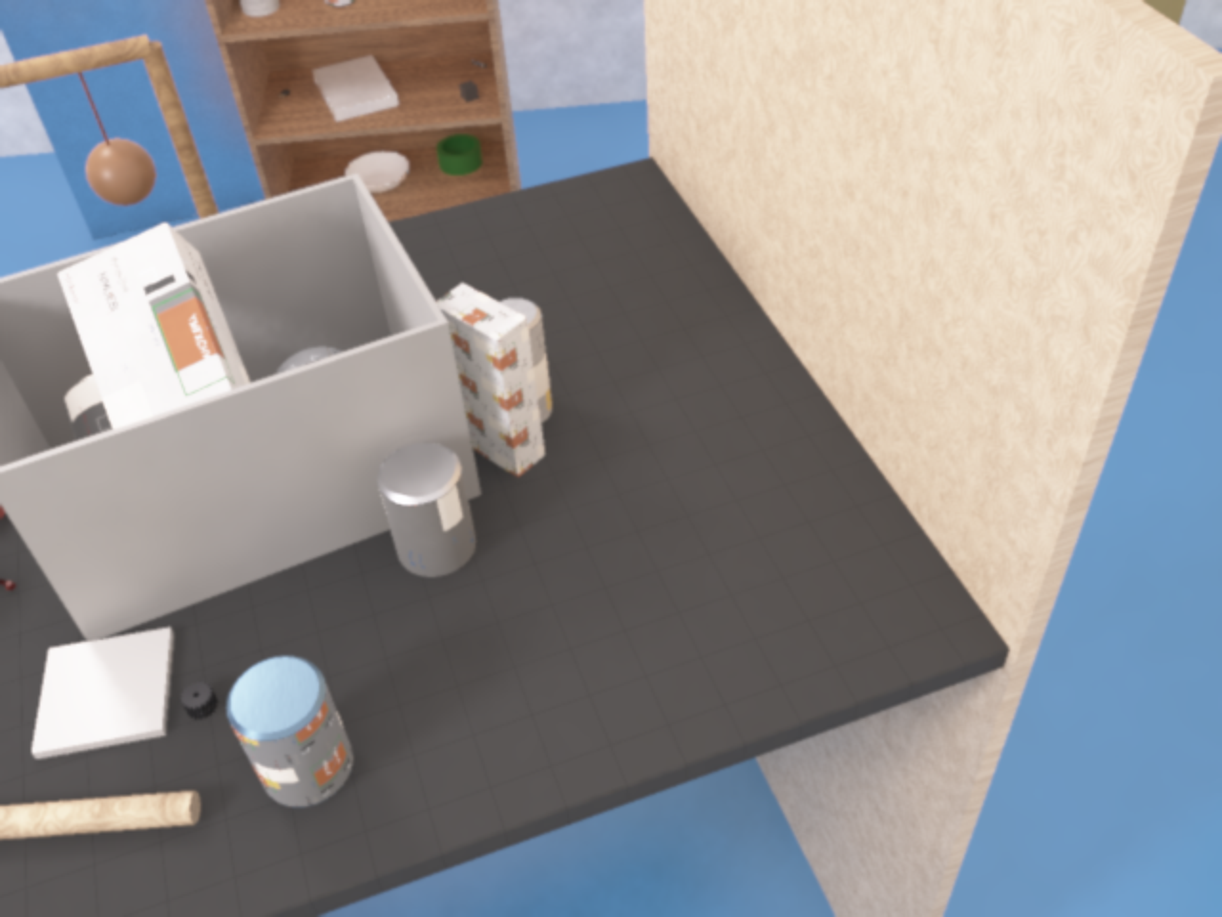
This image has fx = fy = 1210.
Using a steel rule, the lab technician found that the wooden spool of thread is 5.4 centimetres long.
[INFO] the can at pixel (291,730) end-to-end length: 12.4 centimetres
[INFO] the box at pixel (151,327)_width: 11.8 centimetres
